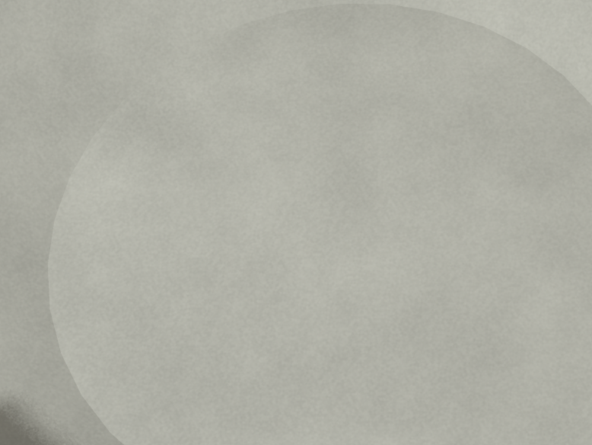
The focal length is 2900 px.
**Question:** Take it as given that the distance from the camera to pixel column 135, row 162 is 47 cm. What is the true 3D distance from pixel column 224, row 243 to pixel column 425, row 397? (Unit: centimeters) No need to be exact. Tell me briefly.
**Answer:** I get 4 cm.

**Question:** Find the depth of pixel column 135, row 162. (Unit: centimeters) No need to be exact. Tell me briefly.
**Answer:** 47 cm, as you mentioned.

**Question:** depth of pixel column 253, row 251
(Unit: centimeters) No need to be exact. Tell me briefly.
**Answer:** 46 cm.

